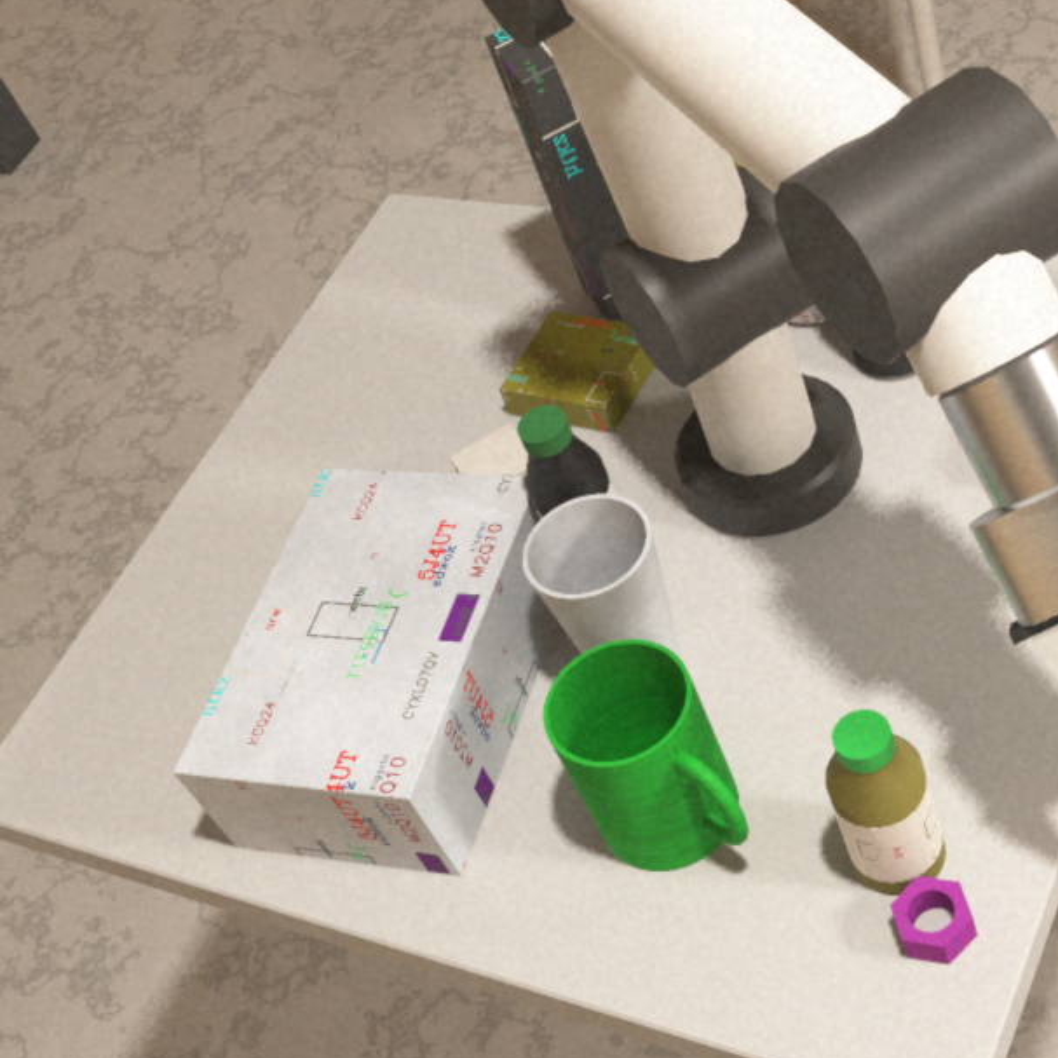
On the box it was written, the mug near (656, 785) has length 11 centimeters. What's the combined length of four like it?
44 centimeters
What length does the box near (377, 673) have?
21 centimeters
